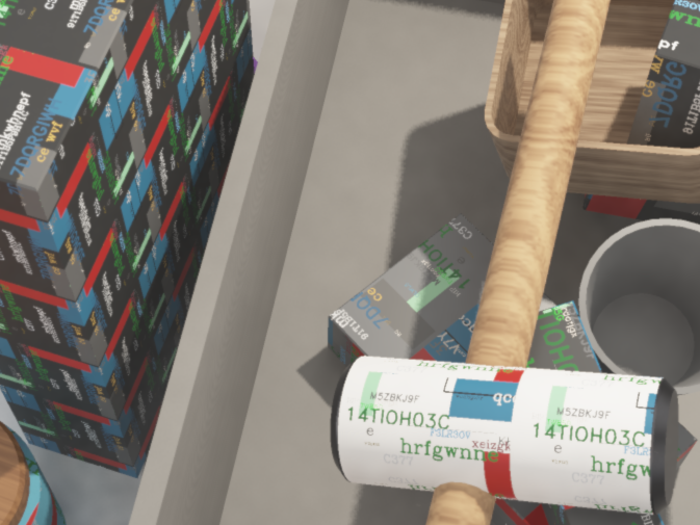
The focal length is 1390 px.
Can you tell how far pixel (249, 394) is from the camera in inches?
27.6
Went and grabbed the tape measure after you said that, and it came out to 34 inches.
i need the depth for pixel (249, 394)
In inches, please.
34
